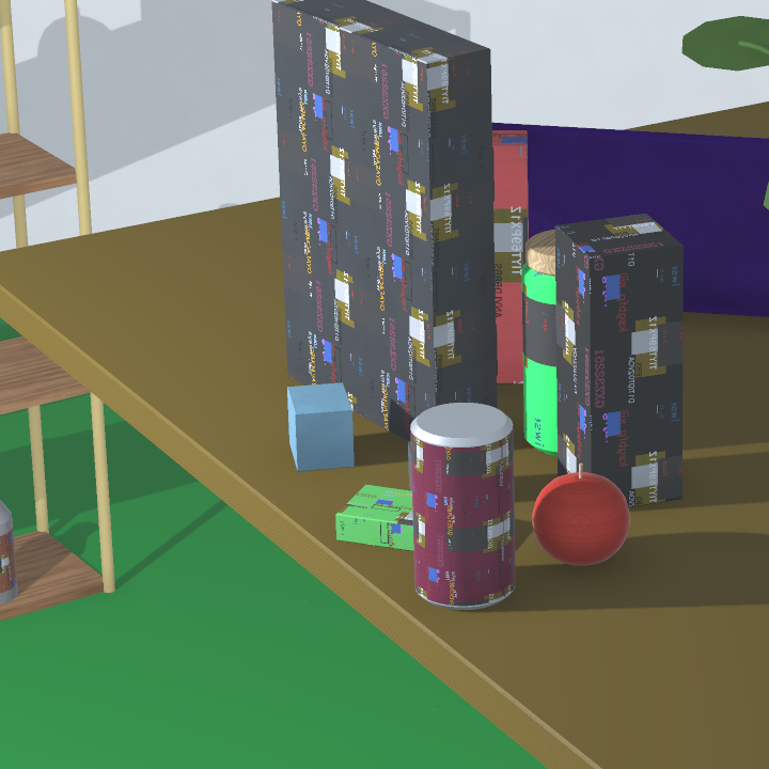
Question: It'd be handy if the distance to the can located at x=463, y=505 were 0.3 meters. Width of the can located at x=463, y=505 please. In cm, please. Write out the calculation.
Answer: Depth ≈ 220.9 cm
Edges: (412, 507), (514, 505)
Apparent size = √((514 - 412)² + (507 - 505)²) = 102 px
Focal length ≈ 3420 px
Real size = depth · apparent size / focal length = 220.9 · 102 / 3420 = 6.6 cm
